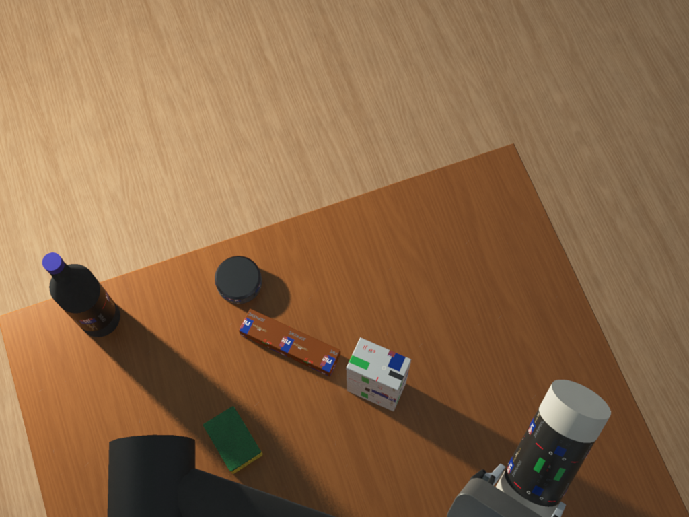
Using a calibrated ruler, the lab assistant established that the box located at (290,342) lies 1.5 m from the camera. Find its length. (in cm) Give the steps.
Depth ~ 150.0 cm (as stated)
Endpoints: (243, 321), (336, 363)
Size in the image = sqrt((336 - 243)**2 + (363 - 321)**2) = 102 px
Focal length ~ 960 px
Real size = depth * size in the image / focal length = 150.0 * 102 / 960 = 15.9 cm
